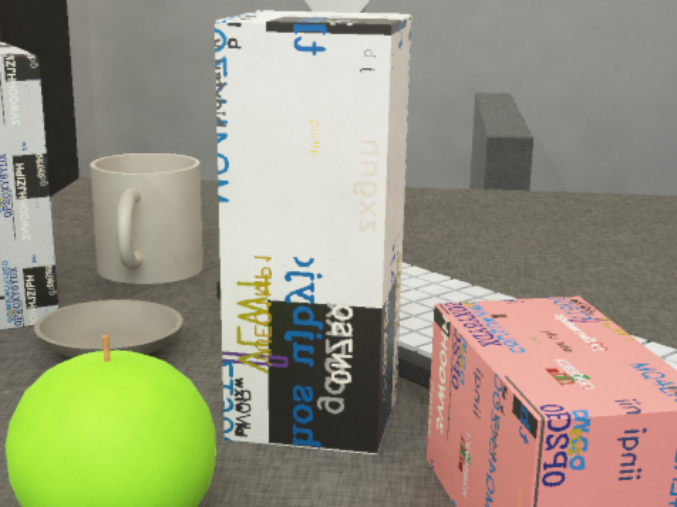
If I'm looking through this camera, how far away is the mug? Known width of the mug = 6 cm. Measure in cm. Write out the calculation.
Actual size = 6.0 cm (given)
Edge pixels: (94, 220), (200, 216)
Size in pixels = sqrt((200 - 94)^2 + (220 - 216)^2) = 106 px
Focal length: about 1060 px
Depth = focal length * actual size / size in pixels = 1060 * 6.0 / 106 = 60.0 cm
